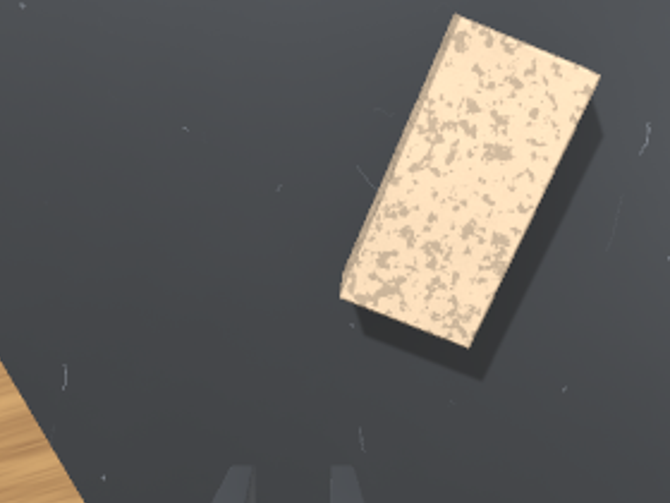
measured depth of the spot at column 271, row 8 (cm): 23.3
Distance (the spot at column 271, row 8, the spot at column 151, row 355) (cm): 12.4
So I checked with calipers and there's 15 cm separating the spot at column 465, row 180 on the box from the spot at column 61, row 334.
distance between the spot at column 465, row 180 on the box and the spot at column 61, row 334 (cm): 15
